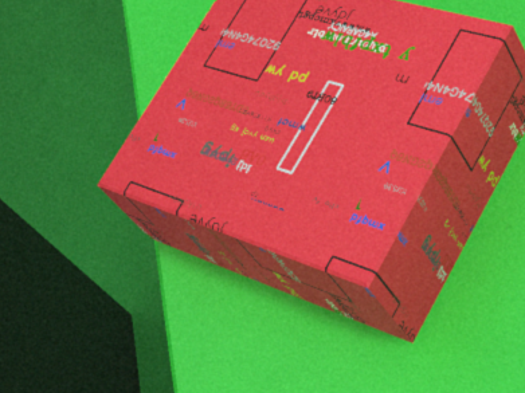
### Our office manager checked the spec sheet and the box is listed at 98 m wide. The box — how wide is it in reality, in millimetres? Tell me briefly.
About 98mm, going by the photo. Is 98 m a typo?

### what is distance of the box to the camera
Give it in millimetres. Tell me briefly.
355mm from the camera.

